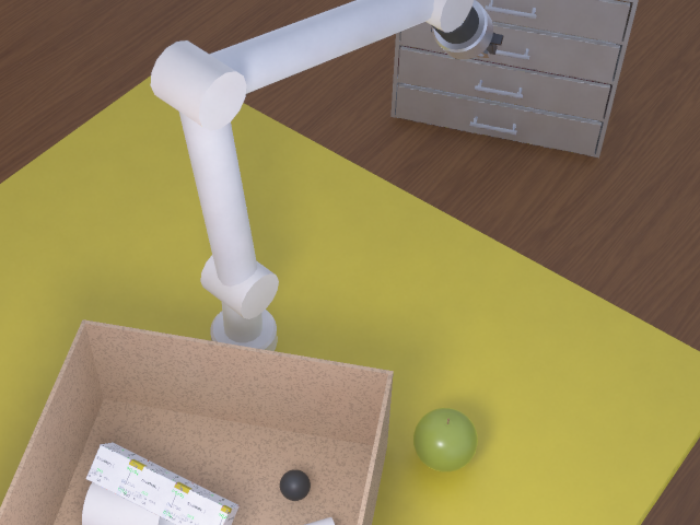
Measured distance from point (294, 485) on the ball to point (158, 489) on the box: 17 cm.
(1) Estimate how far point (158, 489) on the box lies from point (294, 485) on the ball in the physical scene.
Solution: 17 cm
